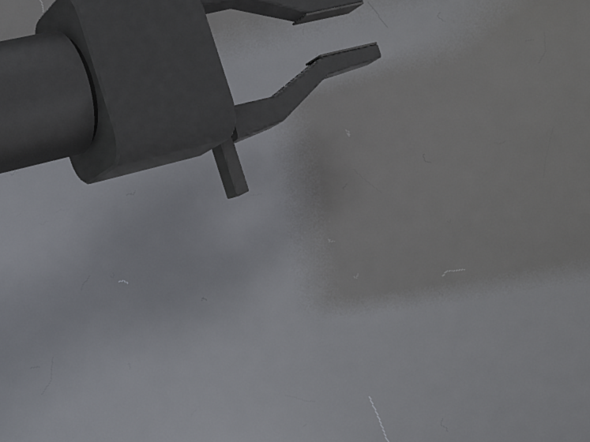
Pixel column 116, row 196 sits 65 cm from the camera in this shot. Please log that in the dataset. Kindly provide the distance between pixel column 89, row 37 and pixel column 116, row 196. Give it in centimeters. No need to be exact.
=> approximately 16 cm
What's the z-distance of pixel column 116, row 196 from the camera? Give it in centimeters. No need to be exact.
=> 65 cm
